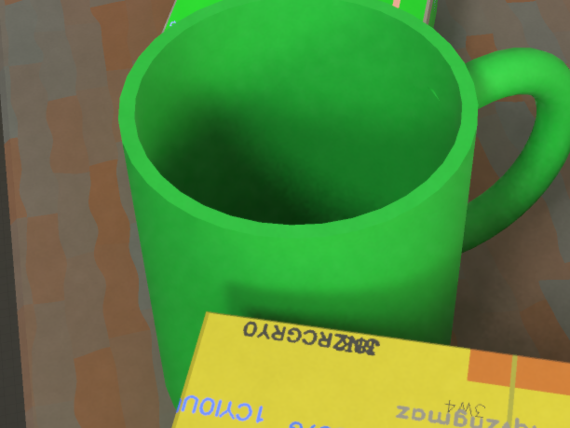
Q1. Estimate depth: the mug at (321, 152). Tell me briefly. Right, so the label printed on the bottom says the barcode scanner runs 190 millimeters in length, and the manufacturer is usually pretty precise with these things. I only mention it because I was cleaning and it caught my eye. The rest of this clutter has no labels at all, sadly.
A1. That's 288 millimeters.

